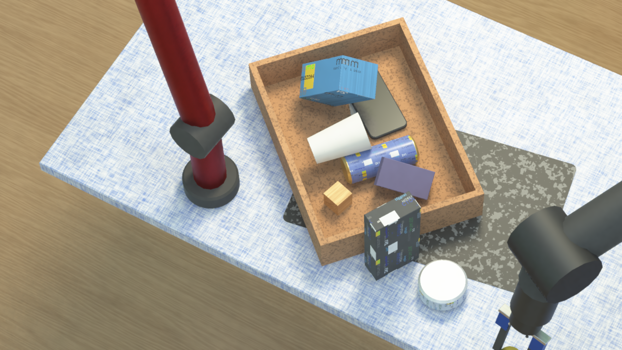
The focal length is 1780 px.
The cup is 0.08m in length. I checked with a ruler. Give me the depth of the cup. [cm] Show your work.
Actual span ~ 8.0 cm (as stated)
Endpoints: (312, 151), (365, 130)
Span in the image = sqrt((365 - 312)**2 + (151 - 130)**2) = 57 px
Distance from the camera = focal length * actual span / span in the image = 1780 * 8.0 / 57 = 249.8 cm
